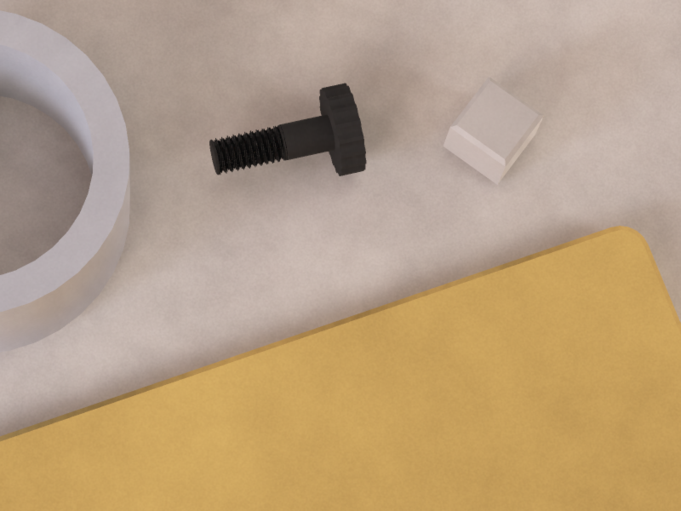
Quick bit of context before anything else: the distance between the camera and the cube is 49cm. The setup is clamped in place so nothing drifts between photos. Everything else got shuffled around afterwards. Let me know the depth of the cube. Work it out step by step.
Distance = 49.0 cm (from the question)
Answer: 49.0 cm
